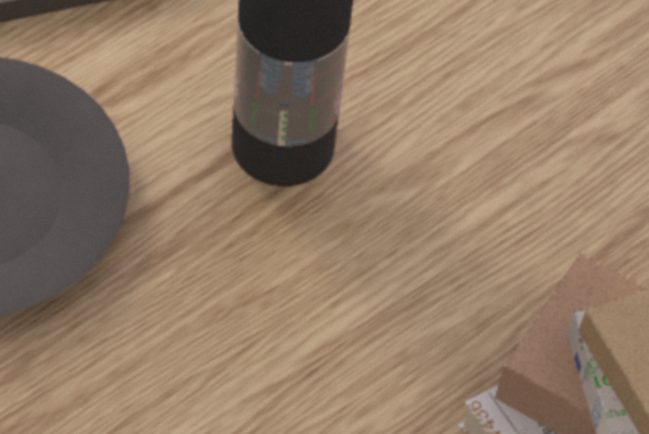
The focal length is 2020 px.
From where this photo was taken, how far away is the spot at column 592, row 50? around 1.223 m
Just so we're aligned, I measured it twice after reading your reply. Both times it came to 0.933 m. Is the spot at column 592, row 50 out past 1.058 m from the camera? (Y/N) N
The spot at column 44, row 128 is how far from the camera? around 0.882 m
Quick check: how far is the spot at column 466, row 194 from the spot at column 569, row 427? around 0.135 m
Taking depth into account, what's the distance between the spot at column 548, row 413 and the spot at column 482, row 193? around 0.129 m
